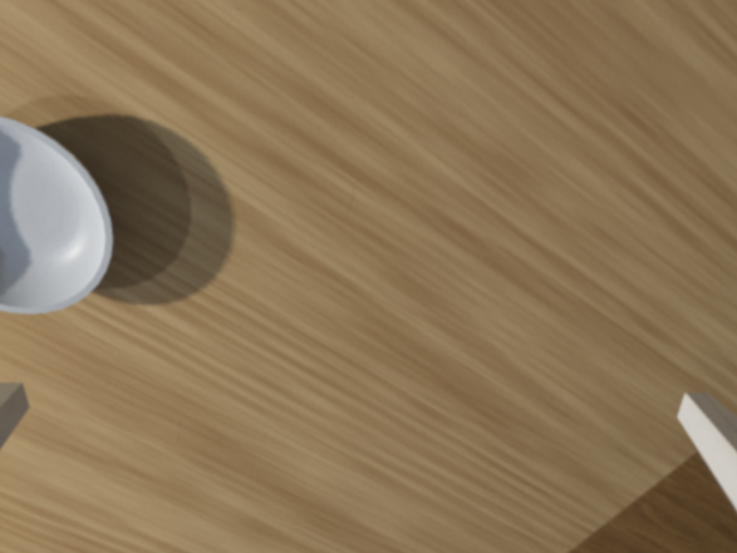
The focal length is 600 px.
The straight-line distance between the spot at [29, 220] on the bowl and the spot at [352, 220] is 5.5 in.
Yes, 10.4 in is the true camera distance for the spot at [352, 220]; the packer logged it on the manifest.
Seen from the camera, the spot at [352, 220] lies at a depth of 10.4 in.
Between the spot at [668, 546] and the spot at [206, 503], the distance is 51 in.
